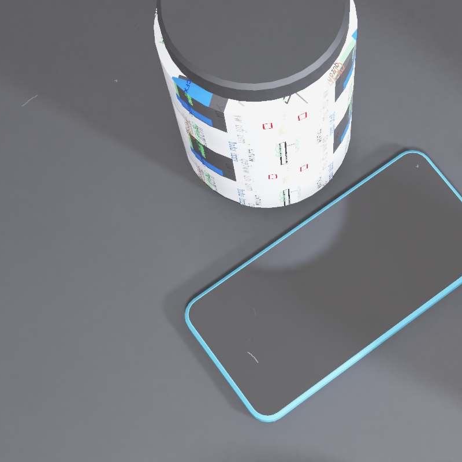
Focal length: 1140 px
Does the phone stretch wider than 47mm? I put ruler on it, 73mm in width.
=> yes
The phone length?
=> 150mm
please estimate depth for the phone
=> 569mm
